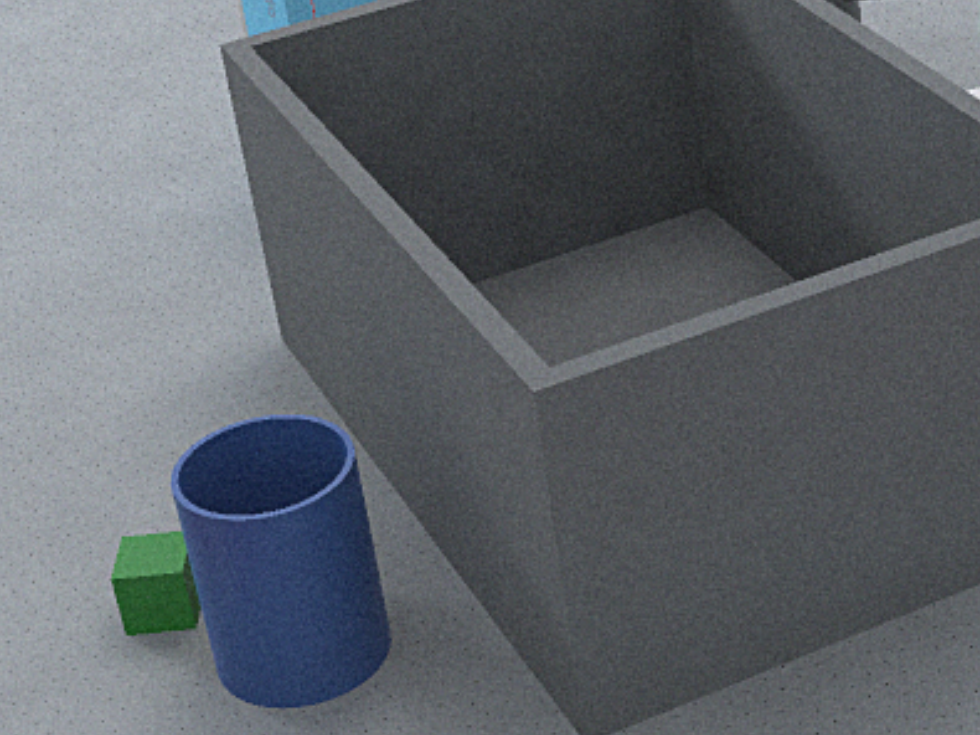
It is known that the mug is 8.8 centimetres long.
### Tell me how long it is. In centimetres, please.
8.8

